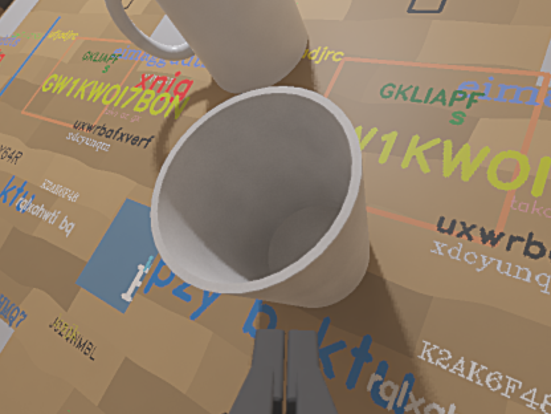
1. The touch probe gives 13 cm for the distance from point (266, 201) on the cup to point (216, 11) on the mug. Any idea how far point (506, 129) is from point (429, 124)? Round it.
about 4 cm
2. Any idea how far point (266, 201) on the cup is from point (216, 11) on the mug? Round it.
13 cm
